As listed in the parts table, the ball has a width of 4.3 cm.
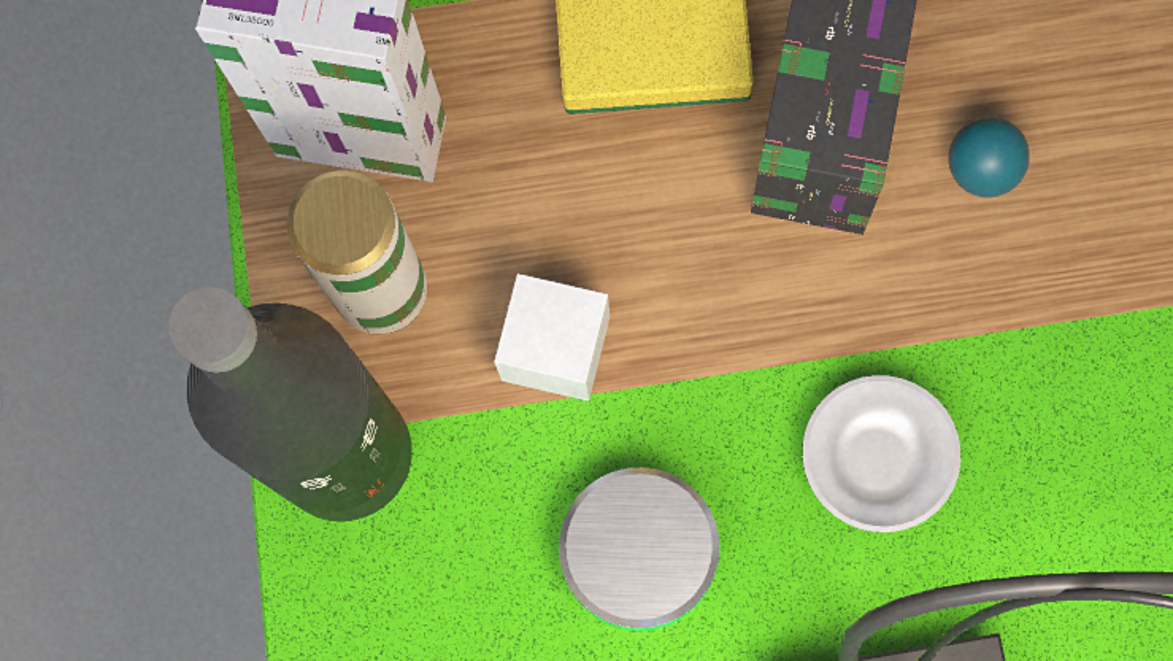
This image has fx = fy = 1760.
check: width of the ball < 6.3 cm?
Yes
